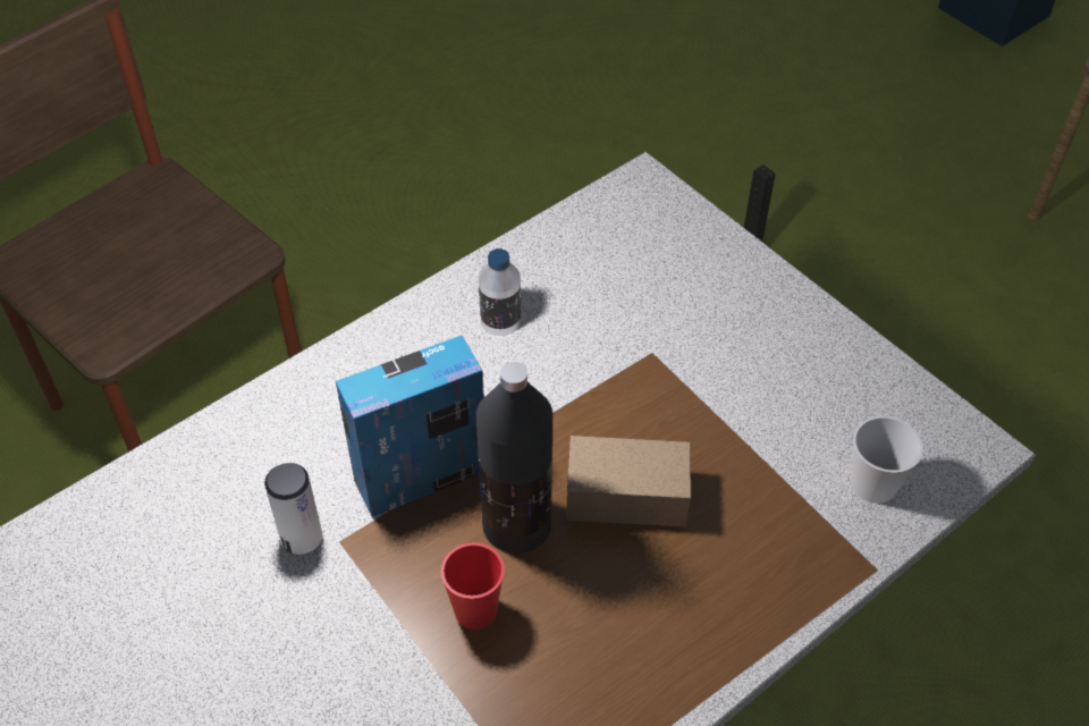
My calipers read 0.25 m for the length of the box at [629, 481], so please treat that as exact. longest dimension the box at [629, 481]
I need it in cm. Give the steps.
Physical span ≈ 25.0 cm (as stated)
There's nothing to calculate: the length is 25.0 cm.
